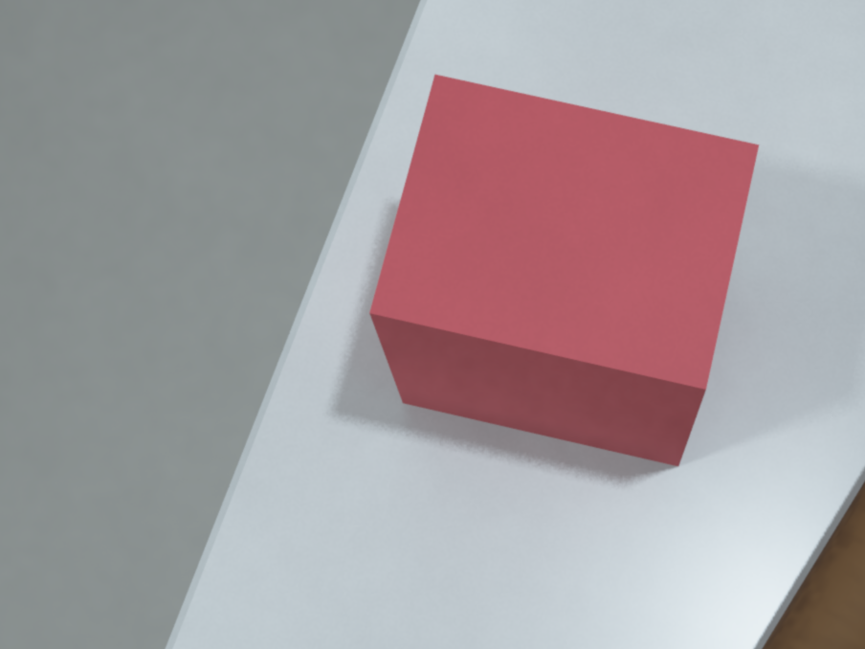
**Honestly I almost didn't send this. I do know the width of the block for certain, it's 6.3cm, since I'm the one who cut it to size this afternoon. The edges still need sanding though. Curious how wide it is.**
6.3cm

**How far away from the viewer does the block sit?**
32.4cm

